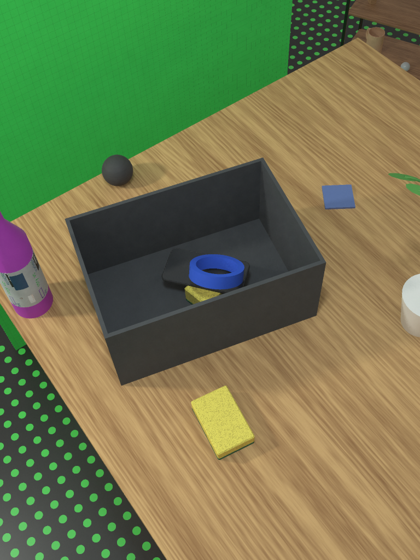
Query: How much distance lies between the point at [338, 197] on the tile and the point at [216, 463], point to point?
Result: 24.3 inches.
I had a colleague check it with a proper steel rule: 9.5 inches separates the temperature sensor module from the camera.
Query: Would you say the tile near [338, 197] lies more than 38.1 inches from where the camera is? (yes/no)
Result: Yes.
